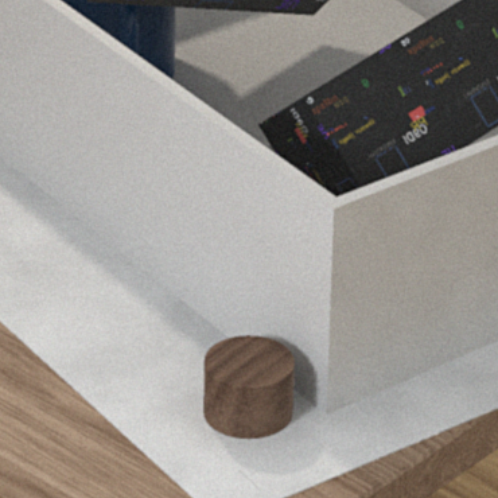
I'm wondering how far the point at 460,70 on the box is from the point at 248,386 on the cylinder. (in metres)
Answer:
0.21
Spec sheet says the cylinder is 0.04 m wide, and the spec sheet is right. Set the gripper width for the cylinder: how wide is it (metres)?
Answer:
0.04
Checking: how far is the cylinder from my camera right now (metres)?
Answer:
1.42
